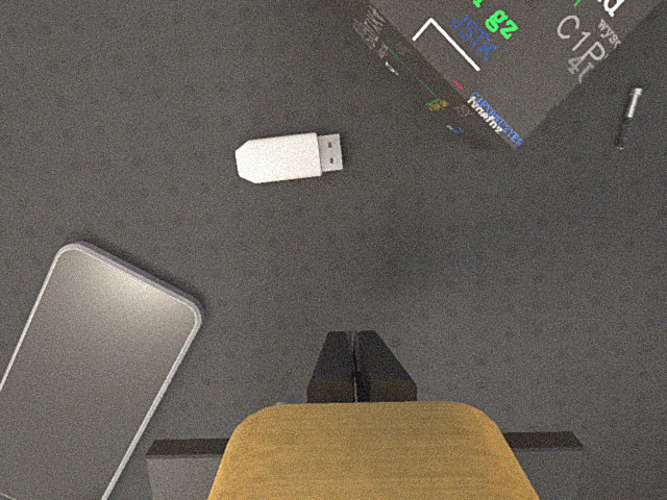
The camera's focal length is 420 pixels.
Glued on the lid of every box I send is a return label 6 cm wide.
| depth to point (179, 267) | 19 cm |
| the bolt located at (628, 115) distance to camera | 17 cm |
